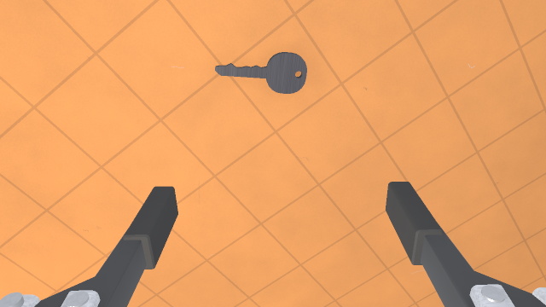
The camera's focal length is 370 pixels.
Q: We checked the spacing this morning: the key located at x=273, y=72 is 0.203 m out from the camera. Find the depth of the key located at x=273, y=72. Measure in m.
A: 0.203 m
